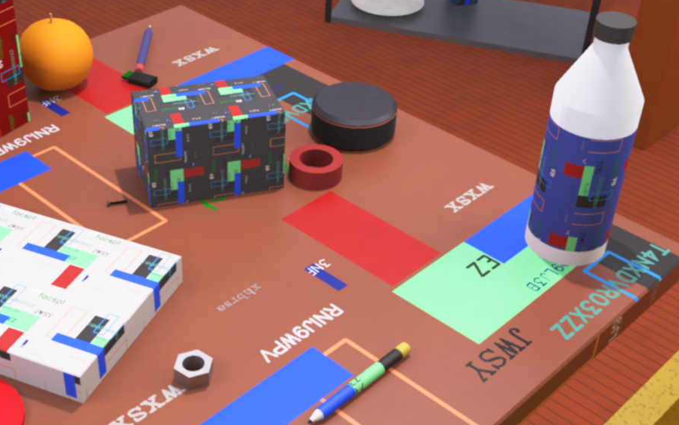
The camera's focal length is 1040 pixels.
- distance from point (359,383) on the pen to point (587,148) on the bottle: 260 mm
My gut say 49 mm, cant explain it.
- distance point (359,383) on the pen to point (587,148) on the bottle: 260 mm
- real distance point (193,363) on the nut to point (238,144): 234 mm
